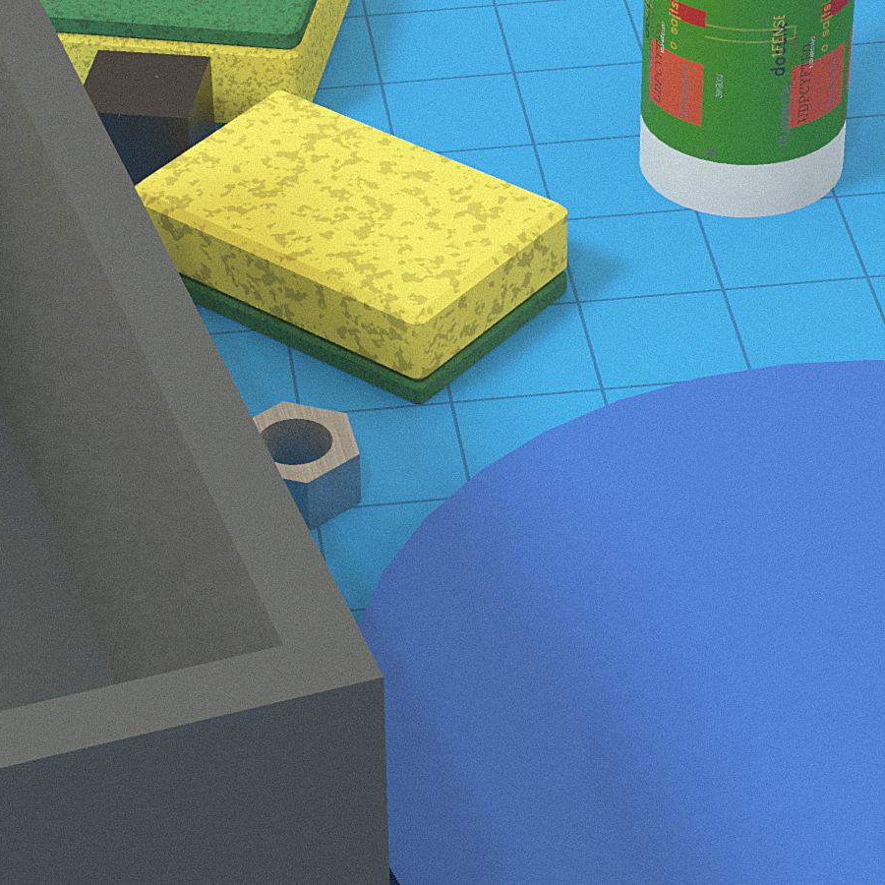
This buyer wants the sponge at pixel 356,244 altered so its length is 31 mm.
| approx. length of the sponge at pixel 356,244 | 94 mm |
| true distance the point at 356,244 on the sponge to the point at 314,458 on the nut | 56 mm |
